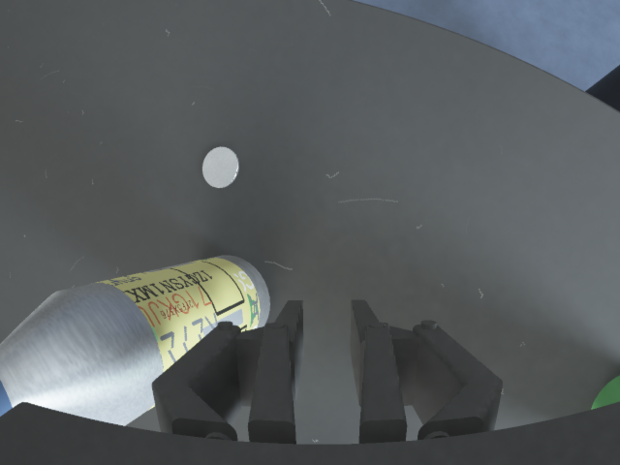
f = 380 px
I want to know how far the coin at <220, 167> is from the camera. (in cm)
around 22.3 cm
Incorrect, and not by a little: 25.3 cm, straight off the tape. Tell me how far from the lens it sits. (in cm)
25.3 cm
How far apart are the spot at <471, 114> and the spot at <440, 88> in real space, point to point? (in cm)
around 2.5 cm
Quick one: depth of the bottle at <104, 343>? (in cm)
around 11.7 cm
